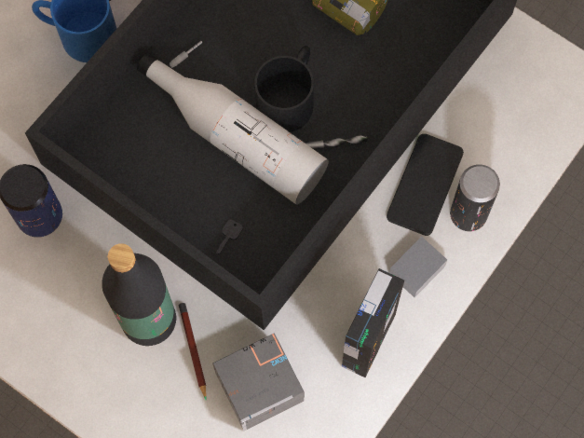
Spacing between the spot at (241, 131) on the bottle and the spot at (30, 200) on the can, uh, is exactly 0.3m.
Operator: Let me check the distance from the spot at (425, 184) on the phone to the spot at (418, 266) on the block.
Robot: approximately 0.13m
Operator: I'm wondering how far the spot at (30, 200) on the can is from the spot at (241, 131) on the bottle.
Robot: 0.3m
